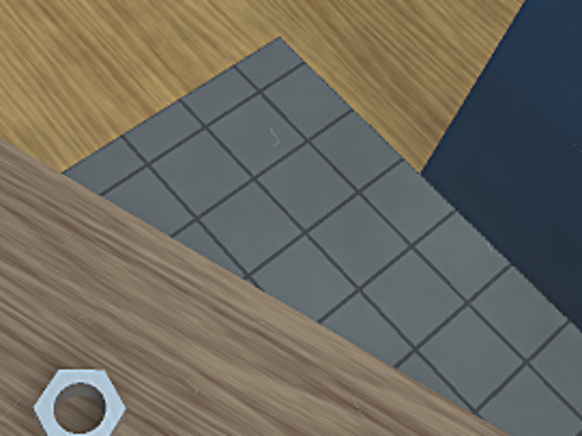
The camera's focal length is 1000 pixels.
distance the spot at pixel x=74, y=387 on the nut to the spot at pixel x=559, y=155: 57 cm
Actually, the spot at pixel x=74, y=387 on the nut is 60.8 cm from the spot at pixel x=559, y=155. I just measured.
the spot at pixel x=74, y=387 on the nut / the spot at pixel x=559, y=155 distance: 60.8 cm
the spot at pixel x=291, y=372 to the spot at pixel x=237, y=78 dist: 13.7 cm
